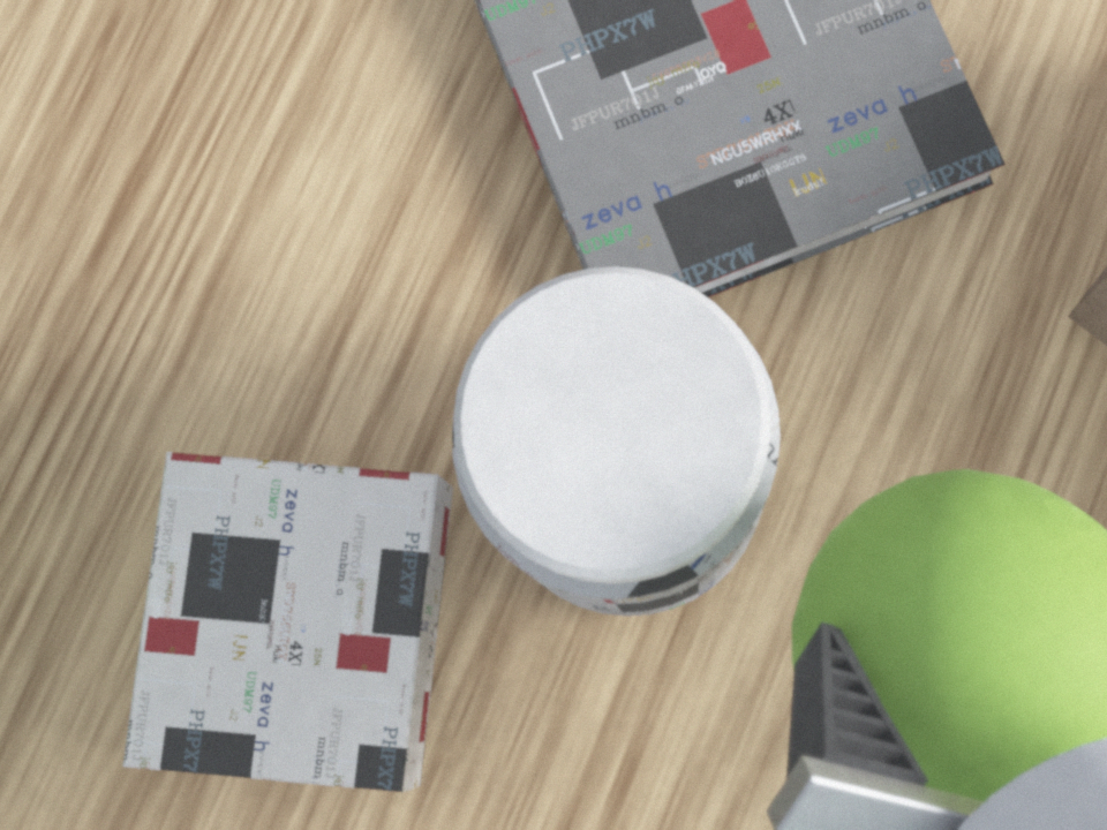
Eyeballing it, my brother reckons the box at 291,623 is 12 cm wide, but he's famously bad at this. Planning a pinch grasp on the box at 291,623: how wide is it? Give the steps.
Distance from the camera ≈ 43.0 cm
Opposite edges: (146, 605), (436, 637)
Size in pixels = sqrt((436 - 146)^2 + (637 - 605)^2) = 292 px
Focal length ≈ 1620 px
True size = distance from the camera * size in pixels / focal length = 43.0 * 292 / 1620 = 7.8 cm
